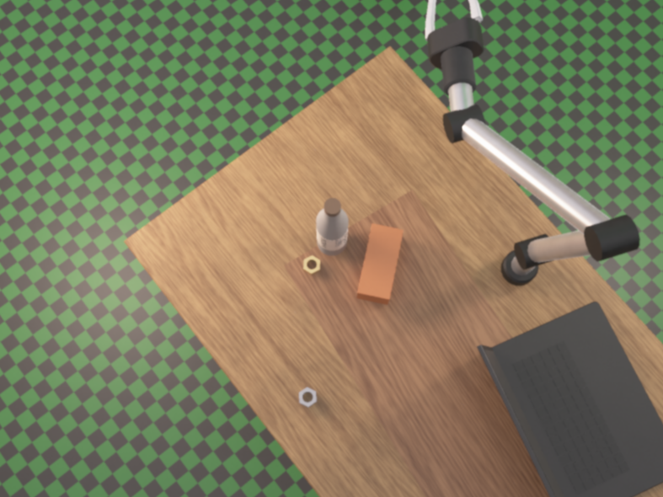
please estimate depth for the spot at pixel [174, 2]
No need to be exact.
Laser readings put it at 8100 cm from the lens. 8100 cm can't be right. It looks like about 257 cm.
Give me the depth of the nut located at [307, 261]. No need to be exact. 163 cm
